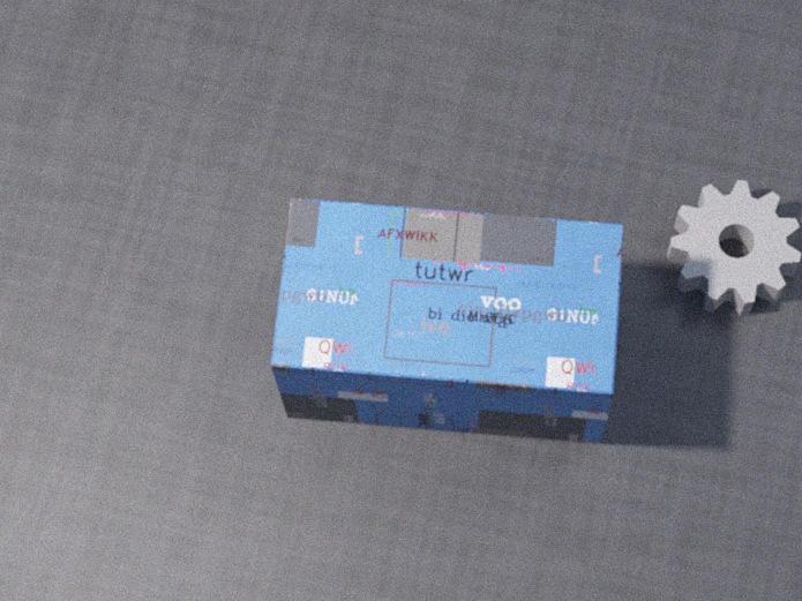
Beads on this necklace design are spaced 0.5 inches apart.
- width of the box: 5 inches
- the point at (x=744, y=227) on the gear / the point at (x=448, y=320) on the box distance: 6 inches
